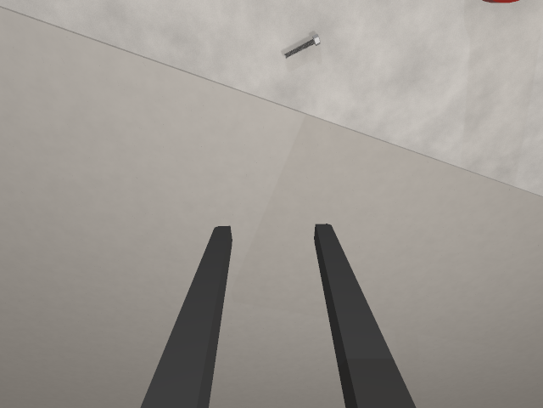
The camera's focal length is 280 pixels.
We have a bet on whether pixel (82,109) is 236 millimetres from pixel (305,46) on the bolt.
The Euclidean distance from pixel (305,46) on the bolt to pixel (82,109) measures 1041 millimetres.
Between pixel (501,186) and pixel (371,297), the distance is 944 millimetres.
